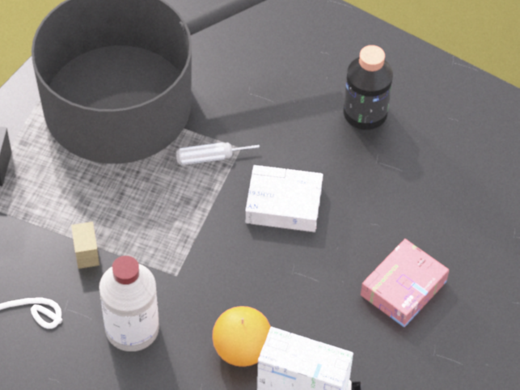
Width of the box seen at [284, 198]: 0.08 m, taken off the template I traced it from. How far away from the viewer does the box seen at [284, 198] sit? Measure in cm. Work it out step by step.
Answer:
True size = 8.0 cm (given)
Edge pixels: (249, 194), (318, 202)
Size in pixels = sqrt((318 - 249)**2 + (202 - 194)**2) = 69 px
Focal length ~ 1500 px
Distance from the camera = focal length * true size / size in pixels = 1500 * 8.0 / 69 = 173.9 cm
